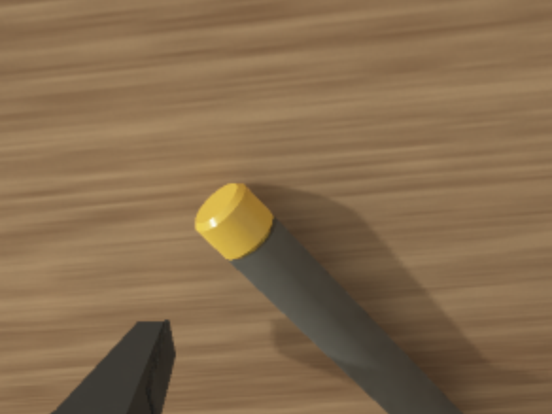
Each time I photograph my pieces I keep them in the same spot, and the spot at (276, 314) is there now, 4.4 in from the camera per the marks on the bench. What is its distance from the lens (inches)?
It's 4.4 in.
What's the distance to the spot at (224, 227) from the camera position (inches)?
That's 3.7 in.
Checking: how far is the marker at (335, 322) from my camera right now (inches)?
Depth: 4 in.
